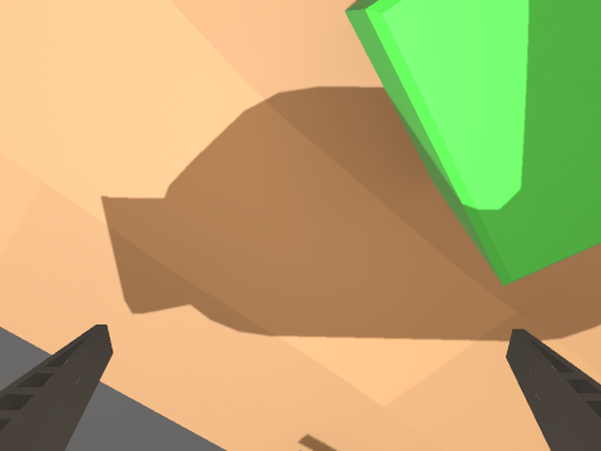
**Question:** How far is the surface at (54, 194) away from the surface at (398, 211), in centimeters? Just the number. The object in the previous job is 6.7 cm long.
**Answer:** 8.9

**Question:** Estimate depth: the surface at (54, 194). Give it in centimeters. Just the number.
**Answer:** 11.2

